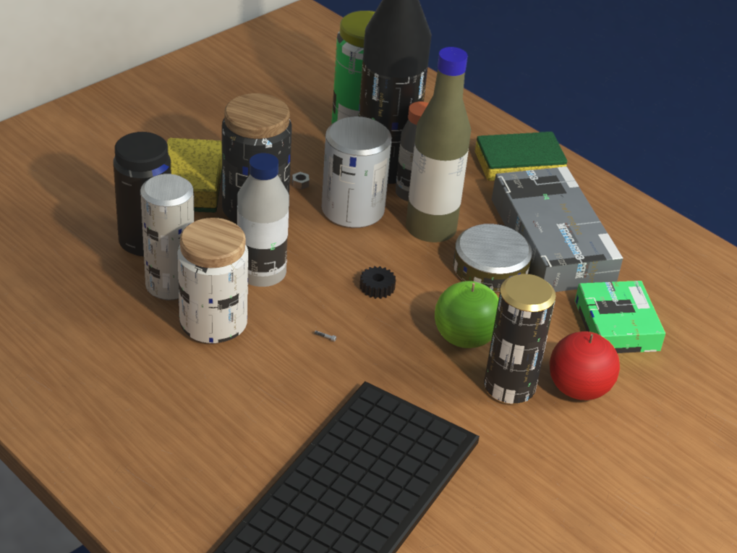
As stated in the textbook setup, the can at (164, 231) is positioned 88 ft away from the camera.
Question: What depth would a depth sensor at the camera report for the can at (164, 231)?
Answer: I think there's been a mix-up: it looks like 4.4 ft, not 88 ft.

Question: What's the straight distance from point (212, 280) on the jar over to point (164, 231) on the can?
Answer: 0.3 ft

